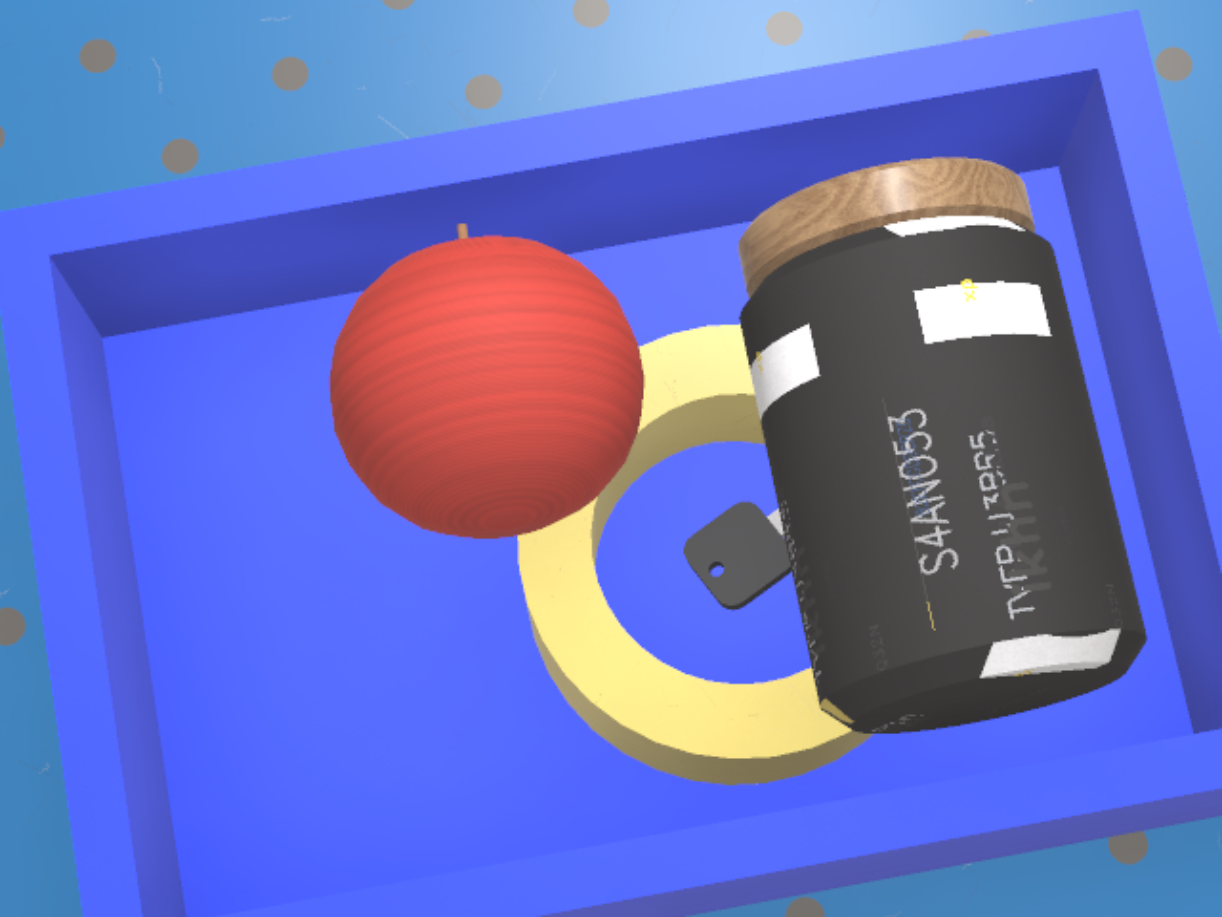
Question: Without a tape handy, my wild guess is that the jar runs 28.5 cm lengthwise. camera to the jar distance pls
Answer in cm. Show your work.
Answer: Physical size ~ 13.6 cm
Edge pixels: (863, 171), (994, 717)
Size in the image = sqrt((994 - 863)**2 + (717 - 171)**2) = 561 px
Focal length ~ 2810 px
Distance from the camera = focal length * physical size / size in the image = 2810 * 13.6 / 561 = 68.1 cm
